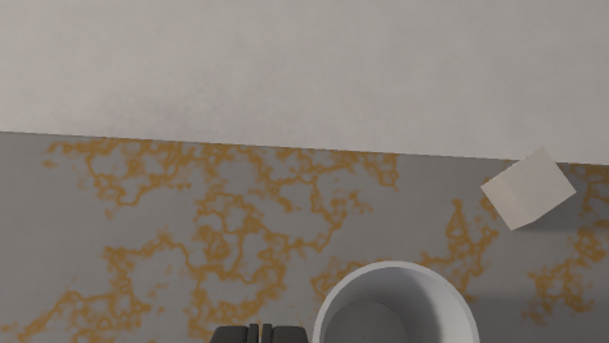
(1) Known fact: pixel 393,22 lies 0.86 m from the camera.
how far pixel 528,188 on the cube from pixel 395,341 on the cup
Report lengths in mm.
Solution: 84
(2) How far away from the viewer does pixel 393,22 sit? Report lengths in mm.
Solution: 860
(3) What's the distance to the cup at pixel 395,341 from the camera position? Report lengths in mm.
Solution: 284
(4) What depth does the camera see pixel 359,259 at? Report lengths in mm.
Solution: 294
